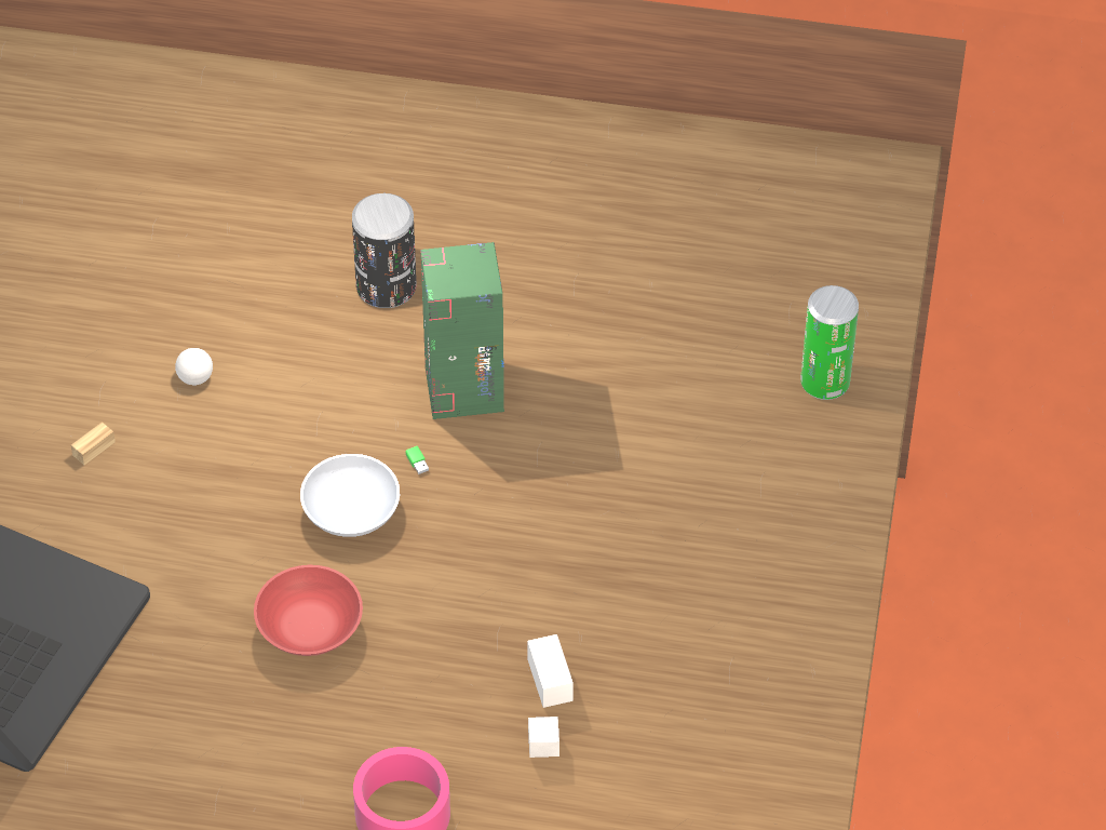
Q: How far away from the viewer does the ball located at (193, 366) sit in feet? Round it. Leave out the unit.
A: 12
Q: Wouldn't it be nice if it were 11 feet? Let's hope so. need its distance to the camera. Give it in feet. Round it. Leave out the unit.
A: 12
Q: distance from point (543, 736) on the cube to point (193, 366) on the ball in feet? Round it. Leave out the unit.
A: 2
